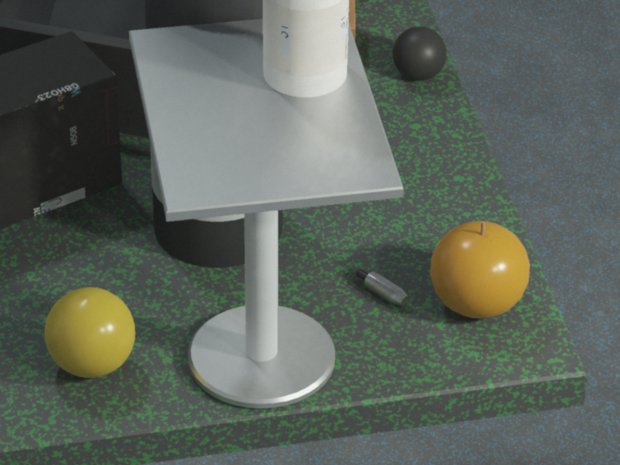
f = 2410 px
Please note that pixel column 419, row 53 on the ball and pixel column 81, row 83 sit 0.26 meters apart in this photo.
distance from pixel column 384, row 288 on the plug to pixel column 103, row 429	0.21 meters
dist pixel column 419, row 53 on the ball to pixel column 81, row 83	0.26 meters
